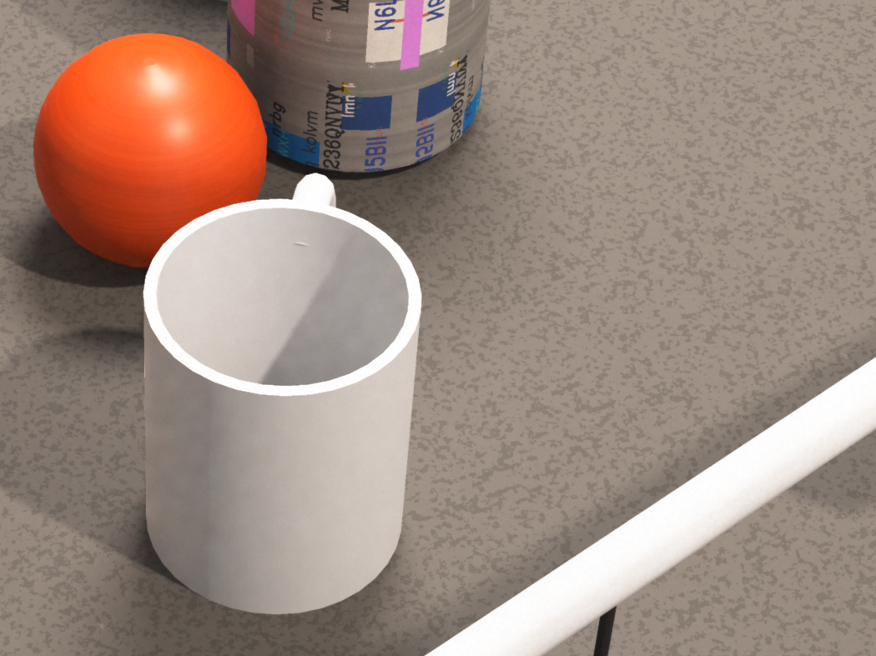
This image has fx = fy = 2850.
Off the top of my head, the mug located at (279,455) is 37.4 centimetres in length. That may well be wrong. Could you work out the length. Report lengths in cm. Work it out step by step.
Depth ≈ 73.1 cm
Endpoints: (282, 199), (282, 613)
Size in pixels = 613 - 199 = 414 px
True size = depth · size in pixels / focal length = 73.1 · 414 / 2850 = 10.6 cm
